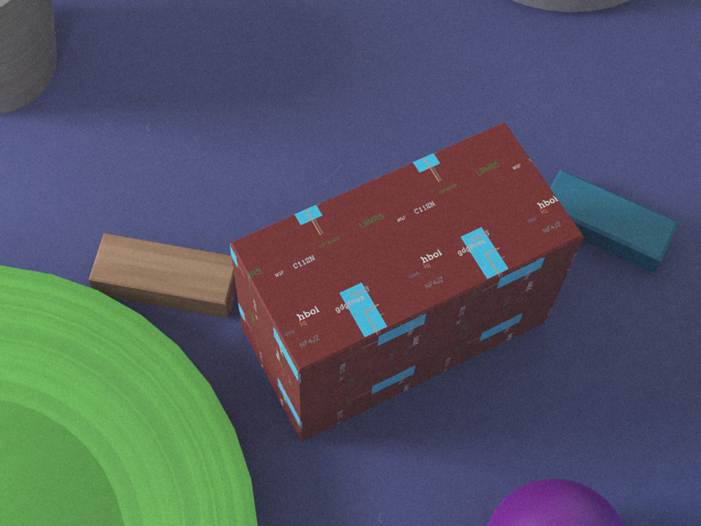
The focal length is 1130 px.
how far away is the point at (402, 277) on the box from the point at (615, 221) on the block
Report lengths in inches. They're about 5.5 in apart.
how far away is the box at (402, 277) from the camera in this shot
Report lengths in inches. Roughly 16.9 in from the viewpoint.
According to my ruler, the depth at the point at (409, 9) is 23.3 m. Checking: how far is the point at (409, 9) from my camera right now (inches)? About 23.3 in, going by the photo. Is 23.3 m a typo?
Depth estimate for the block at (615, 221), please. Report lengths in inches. 20.5 in from the camera.
